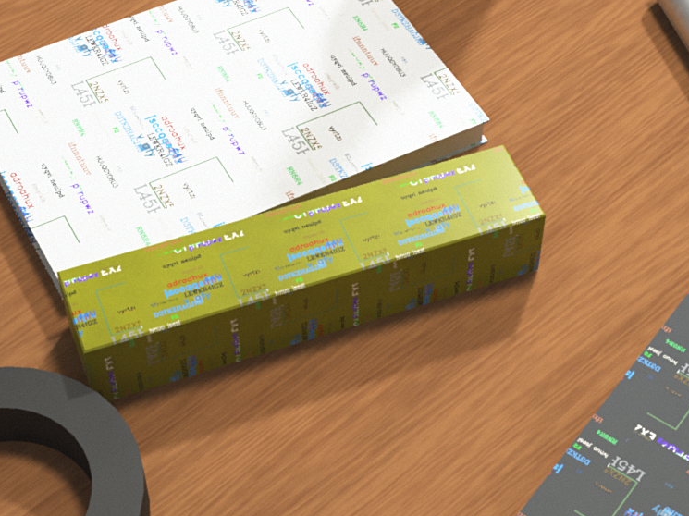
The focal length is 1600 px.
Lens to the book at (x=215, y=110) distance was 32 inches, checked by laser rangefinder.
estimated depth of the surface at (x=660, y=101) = 33 inches
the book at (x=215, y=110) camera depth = 32 inches
